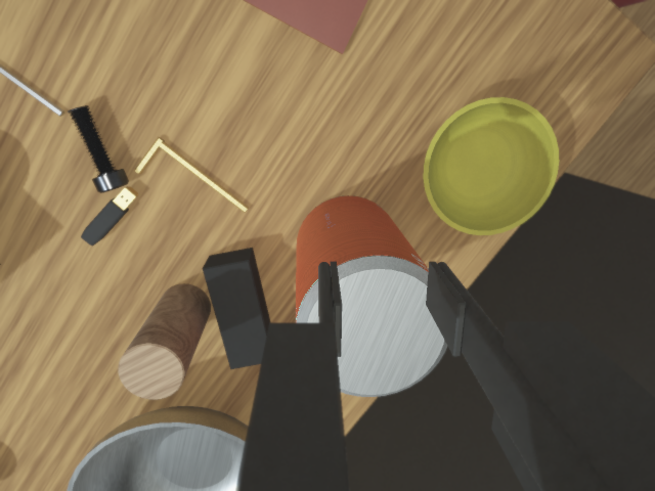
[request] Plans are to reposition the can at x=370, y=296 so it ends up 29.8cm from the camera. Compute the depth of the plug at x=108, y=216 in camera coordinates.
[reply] 28.1cm.
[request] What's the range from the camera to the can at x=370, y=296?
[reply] 18.5cm.
